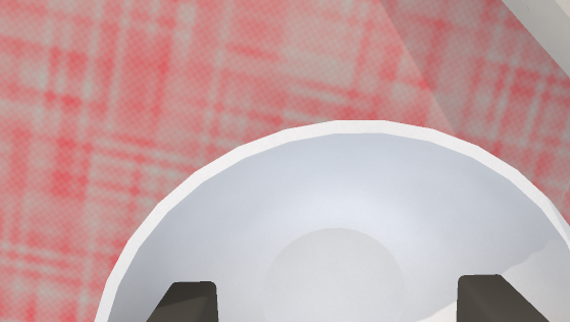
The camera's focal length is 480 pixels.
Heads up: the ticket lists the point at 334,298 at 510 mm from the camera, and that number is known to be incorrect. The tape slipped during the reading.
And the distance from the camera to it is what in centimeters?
17.4cm

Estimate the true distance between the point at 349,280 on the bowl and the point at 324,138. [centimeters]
7cm

